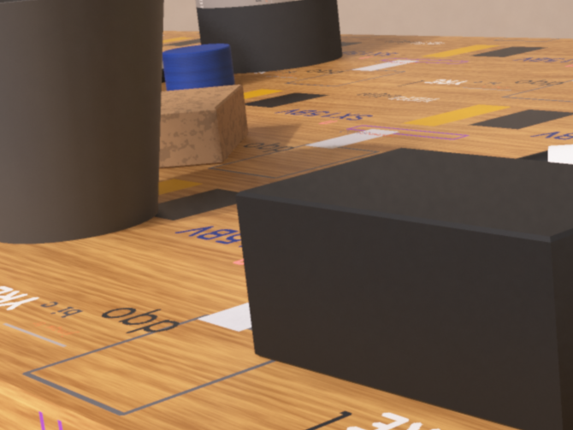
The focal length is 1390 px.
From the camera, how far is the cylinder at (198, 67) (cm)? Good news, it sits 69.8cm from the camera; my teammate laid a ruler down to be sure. 69.8cm
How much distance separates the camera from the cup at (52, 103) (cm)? 39.4cm
